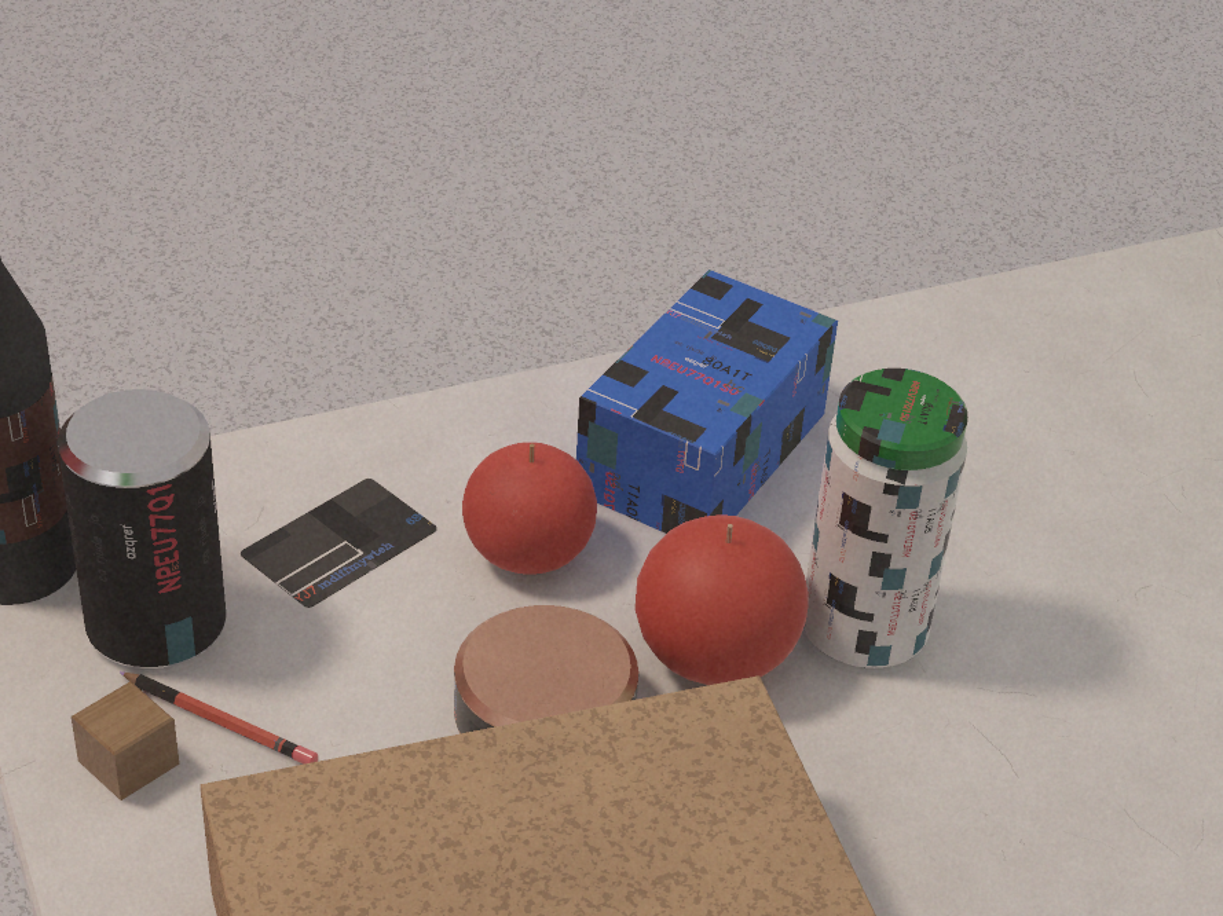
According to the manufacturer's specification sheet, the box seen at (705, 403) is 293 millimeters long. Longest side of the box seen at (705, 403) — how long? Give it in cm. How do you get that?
Real size: about 29.3 cm (as stated)
Answer: 29.3 cm
